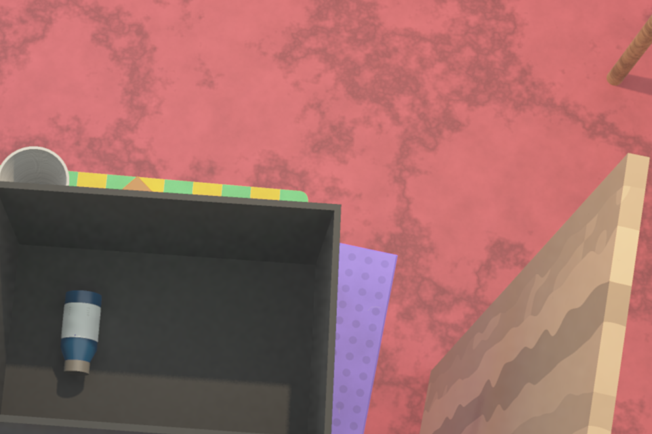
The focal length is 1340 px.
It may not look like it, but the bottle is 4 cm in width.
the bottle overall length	9 cm
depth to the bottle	146 cm
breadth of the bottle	4 cm
